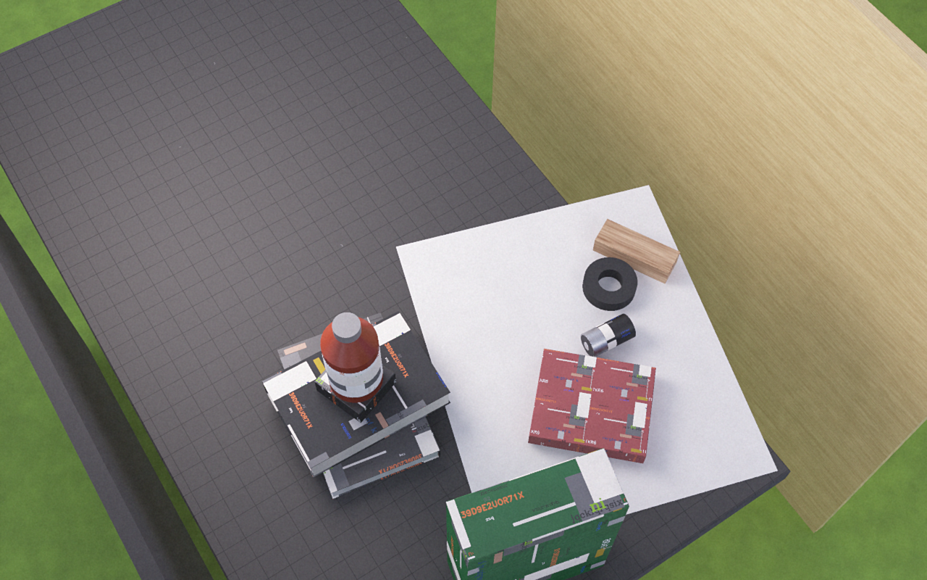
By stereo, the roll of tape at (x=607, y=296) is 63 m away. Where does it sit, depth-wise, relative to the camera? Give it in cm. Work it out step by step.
63 m can't be right, so I'll go by the picture.
Physical span ~ 6.7 cm
Edge pixels: (584, 277), (635, 290)
Apparent span = sqrt((635 - 584)**2 + (290 - 277)**2) = 53 px
Focal length ~ 1100 px
Distance from the camera = focal length * physical span / apparent span = 1100 * 6.7 / 53 = 139.1 cm
